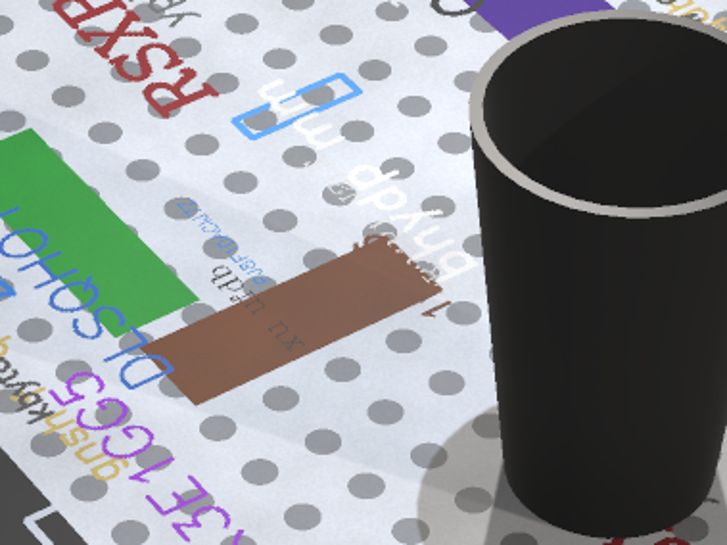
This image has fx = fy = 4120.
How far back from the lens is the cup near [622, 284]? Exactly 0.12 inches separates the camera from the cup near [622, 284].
Roughly 33.8 inches. The 0.12 inches figure must have the wrong number or unit.

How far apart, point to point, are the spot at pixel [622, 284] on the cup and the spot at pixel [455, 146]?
6.7 inches

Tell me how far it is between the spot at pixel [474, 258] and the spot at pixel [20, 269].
4.3 inches

